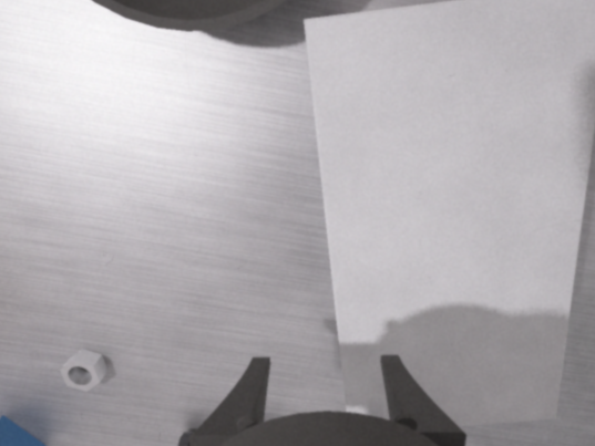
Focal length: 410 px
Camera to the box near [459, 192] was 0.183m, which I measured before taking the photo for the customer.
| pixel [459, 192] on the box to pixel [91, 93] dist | 0.187m |
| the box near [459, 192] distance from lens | 0.183m |
